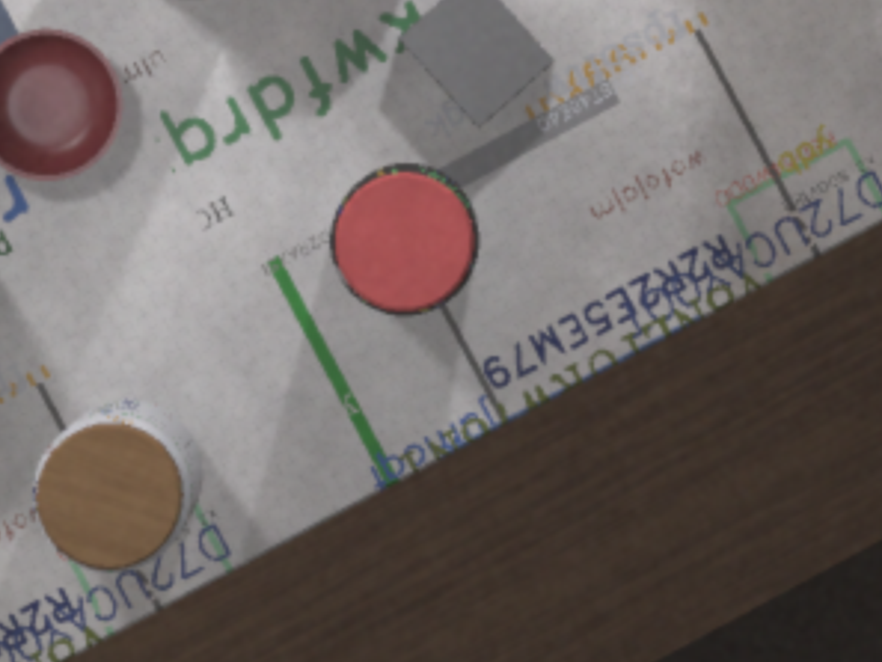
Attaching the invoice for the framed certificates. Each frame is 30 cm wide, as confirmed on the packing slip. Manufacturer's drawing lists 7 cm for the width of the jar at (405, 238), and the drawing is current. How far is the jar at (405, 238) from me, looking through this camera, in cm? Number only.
231
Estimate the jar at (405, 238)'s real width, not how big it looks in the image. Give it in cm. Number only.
7
